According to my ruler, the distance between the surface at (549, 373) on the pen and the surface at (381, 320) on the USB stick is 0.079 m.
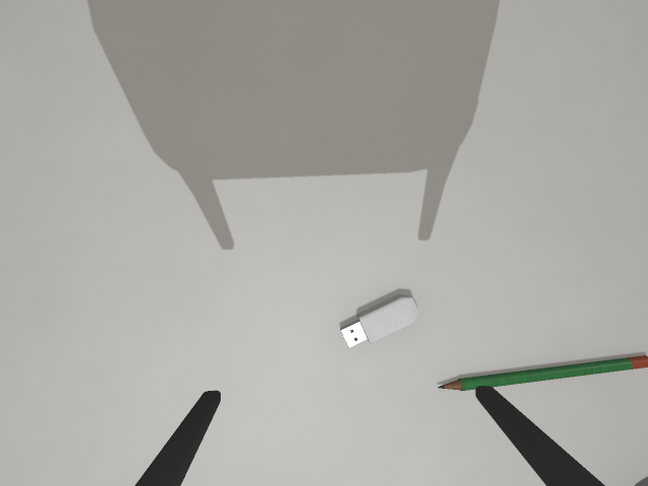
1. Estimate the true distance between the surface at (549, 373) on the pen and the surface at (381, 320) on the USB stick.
No need to estimate: it's 0.079 m.
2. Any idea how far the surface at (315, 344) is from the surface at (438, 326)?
It comes to 0.054 m.
